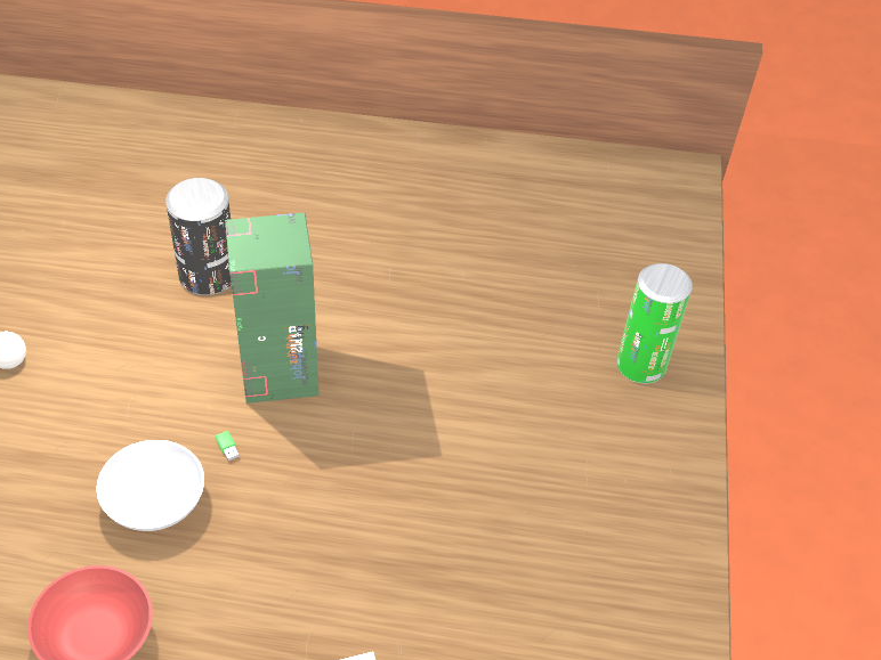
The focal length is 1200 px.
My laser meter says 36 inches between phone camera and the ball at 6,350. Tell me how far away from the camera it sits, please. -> The ball at 6,350 sits 36 inches from the camera.
